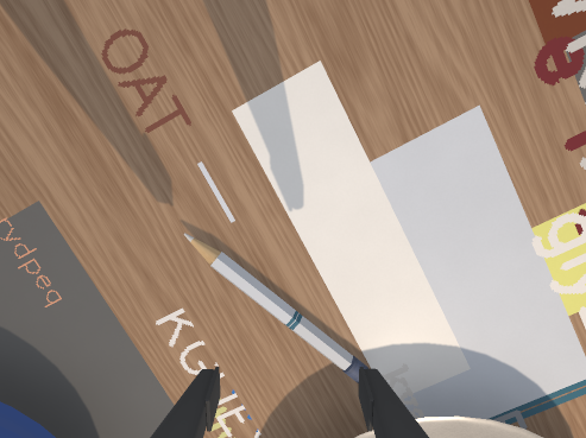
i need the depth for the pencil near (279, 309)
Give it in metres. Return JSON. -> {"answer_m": 0.144}
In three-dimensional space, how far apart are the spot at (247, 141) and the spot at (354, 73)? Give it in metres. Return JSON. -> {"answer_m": 0.047}
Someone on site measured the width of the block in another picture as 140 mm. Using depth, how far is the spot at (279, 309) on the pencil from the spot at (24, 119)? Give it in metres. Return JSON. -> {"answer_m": 0.125}
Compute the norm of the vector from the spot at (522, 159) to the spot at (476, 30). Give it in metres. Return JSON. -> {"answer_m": 0.051}
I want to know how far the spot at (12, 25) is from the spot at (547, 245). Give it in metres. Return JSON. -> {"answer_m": 0.221}
